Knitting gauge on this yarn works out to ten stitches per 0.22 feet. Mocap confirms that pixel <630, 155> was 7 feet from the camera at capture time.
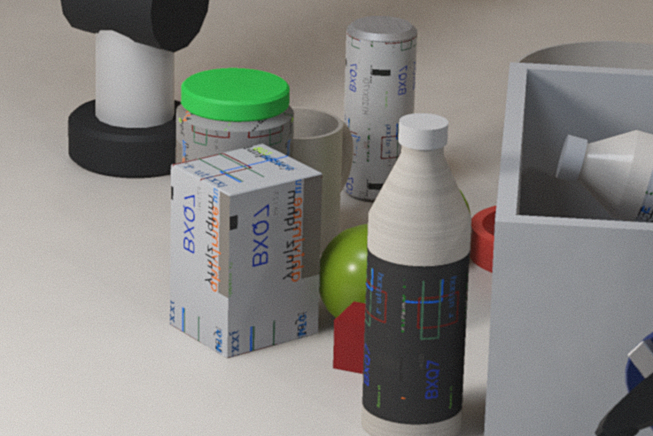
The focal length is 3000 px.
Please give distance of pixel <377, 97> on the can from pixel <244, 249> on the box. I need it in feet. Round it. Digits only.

1

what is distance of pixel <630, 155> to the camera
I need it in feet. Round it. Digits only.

7

